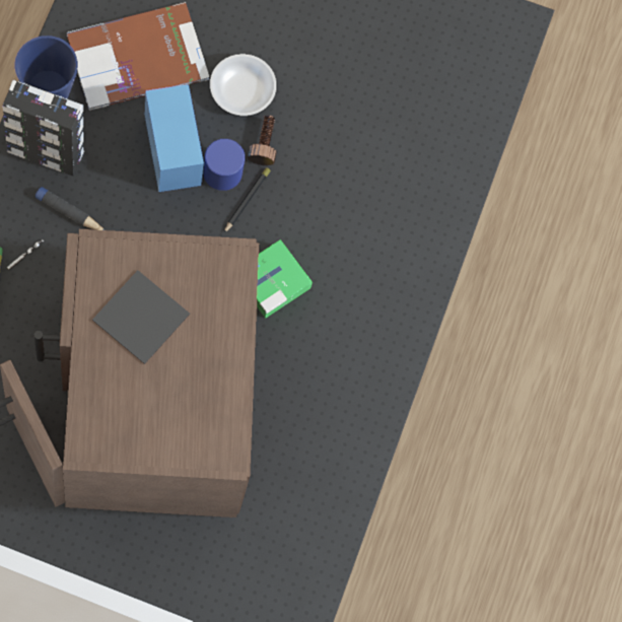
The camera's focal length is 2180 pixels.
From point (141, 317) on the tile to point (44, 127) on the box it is 0.32 meters.
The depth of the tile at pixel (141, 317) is 2.71 meters.
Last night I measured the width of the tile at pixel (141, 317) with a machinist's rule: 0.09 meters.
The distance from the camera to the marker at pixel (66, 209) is 3.14 meters.
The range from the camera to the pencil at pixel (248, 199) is 3.15 meters.
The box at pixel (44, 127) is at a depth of 3.03 meters.
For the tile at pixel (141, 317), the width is 0.09 meters.
